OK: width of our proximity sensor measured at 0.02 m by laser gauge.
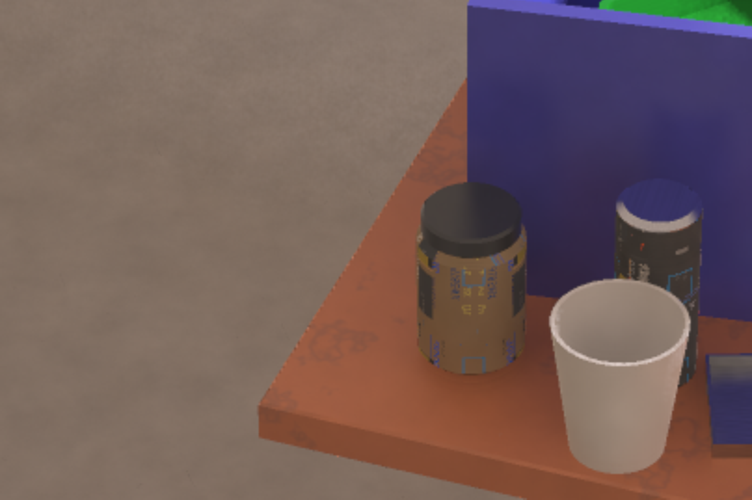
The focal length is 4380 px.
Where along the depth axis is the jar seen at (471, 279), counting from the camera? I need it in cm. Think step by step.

Physical span: about 6.7 cm
Edge pixels: (417, 278), (525, 278)
Span in pixels = 525 - 417 = 108 px
Distance from the camera = focal length * physical span / span in pixels = 4380 * 6.7 / 108 = 271.7 cm
